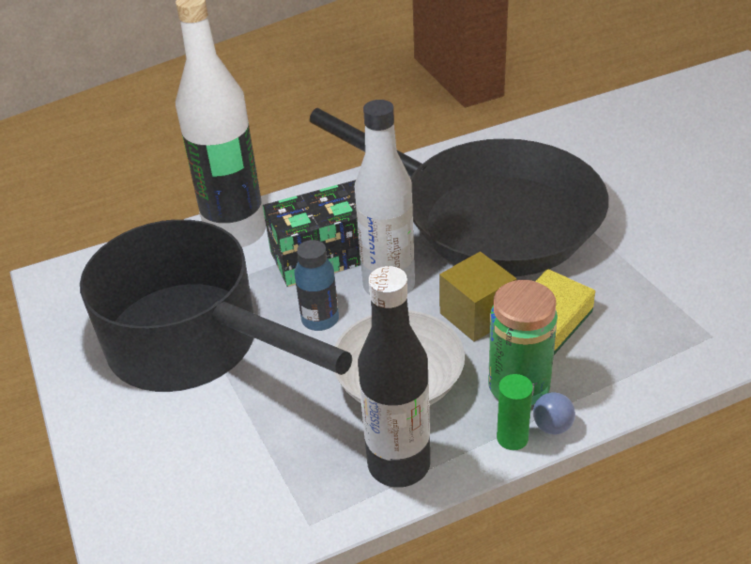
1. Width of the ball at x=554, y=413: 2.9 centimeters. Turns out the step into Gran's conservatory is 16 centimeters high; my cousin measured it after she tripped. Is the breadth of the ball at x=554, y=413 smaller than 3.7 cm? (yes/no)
Yes.
